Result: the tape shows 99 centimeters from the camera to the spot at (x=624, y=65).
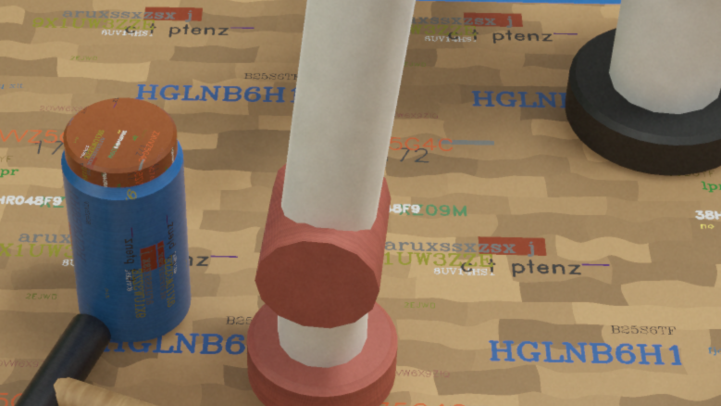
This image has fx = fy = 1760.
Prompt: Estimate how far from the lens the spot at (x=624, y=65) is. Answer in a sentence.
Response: The depth is 99 centimeters.

